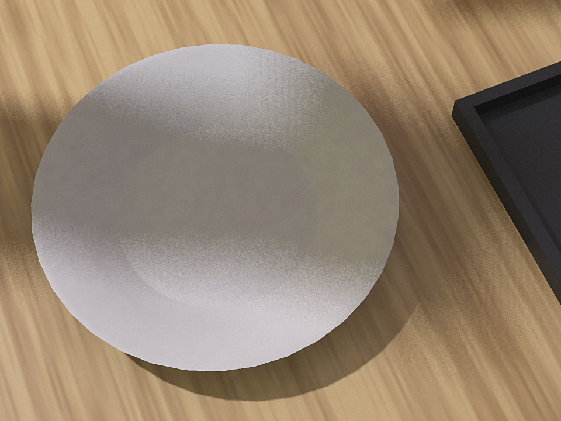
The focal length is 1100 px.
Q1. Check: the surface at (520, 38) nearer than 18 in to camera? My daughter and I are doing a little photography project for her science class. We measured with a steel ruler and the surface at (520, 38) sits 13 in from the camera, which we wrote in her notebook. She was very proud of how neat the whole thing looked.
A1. Yes

